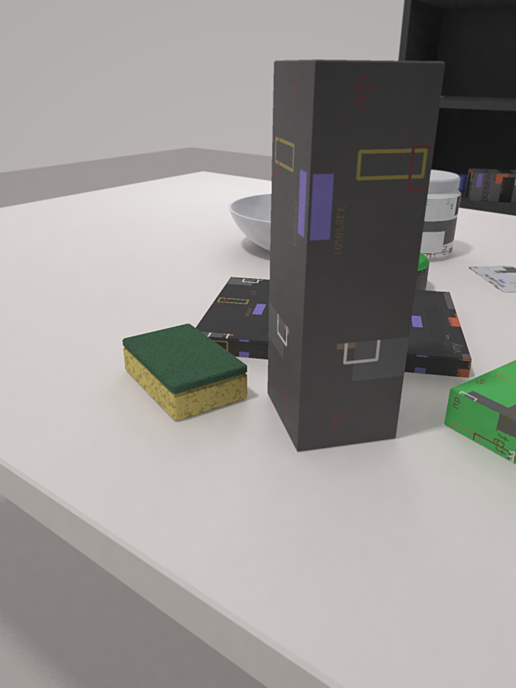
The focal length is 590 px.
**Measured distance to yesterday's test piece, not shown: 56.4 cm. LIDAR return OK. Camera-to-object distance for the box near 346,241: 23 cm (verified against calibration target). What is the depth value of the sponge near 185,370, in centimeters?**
29.6

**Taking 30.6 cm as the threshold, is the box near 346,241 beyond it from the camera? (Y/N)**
N

